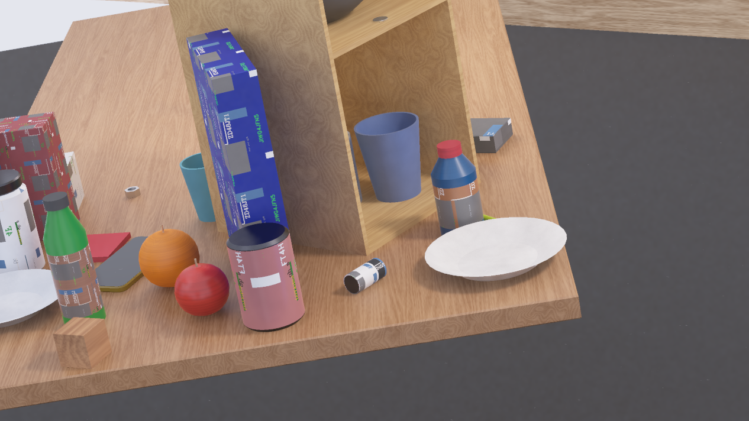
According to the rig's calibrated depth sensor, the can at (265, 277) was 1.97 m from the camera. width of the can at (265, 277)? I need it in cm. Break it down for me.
Distance from the camera = 197.0 cm, as given
Edges: (235, 283), (296, 270)
Size in pixels = sqrt((296 - 235)**2 + (283 - 270)**2) = 62 px
Focal length ~ 1930 px
Physical size = distance from the camera * size in pixels / focal length = 197.0 * 62 / 1930 = 6.3 cm
